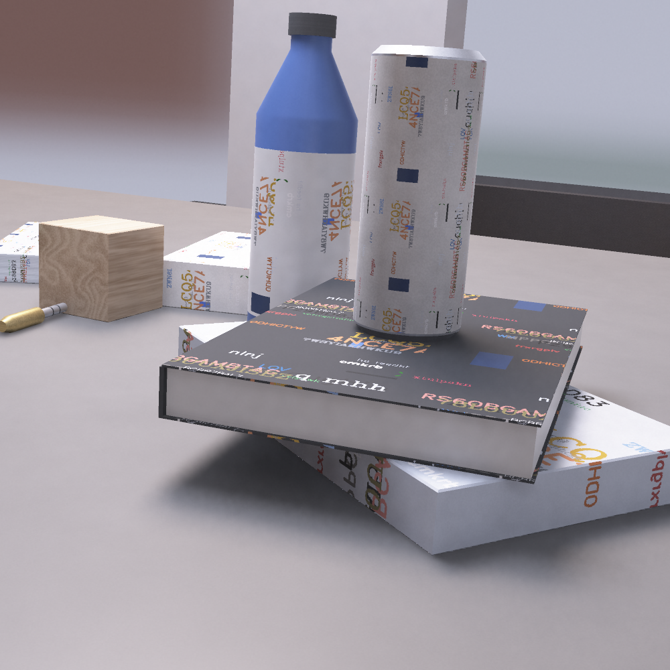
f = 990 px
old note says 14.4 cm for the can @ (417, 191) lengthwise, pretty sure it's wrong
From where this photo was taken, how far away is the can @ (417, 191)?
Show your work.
Physical span ~ 13.3 cm
Endpoints: (403, 341), (430, 46)
Span in pixels = sqrt((430 - 403)**2 + (341 - 46)**2) = 296 px
Depth = focal length * physical span / span in pixels = 990 * 13.3 / 296 = 44.5 cm
